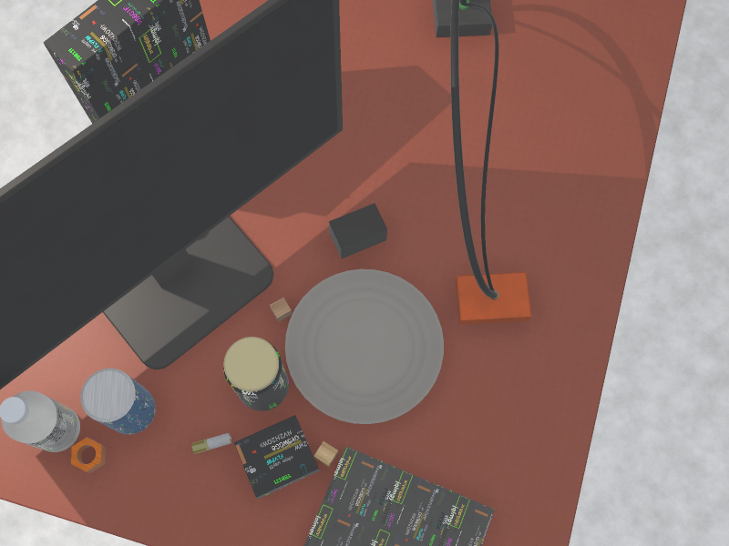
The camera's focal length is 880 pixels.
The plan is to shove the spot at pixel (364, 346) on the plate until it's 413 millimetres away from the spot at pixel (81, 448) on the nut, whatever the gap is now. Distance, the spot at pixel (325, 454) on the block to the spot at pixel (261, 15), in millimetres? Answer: 572 millimetres
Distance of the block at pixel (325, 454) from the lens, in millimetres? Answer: 1144 millimetres
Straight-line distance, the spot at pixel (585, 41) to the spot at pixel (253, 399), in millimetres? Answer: 753 millimetres
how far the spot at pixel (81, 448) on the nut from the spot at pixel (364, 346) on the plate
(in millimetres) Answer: 394 millimetres
